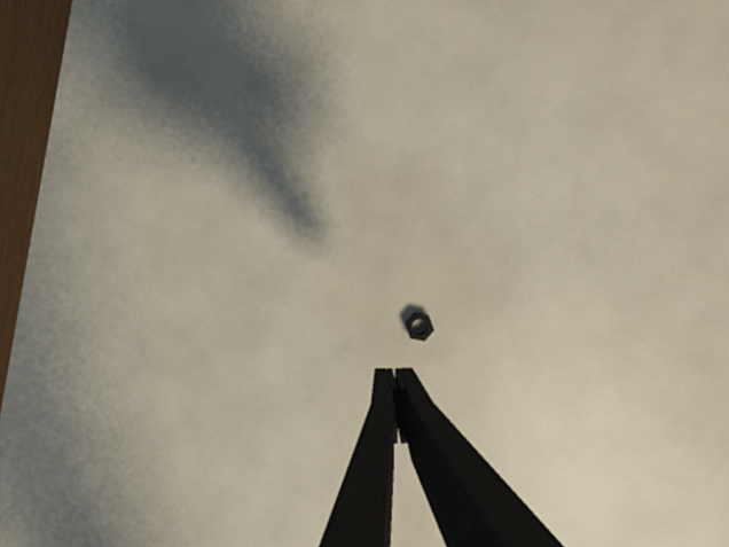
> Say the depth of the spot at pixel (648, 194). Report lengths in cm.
21.5 centimeters
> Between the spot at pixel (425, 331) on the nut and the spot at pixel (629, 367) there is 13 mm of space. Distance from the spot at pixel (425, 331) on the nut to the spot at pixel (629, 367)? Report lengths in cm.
13 mm can't be right. It looks like about 13 centimeters.
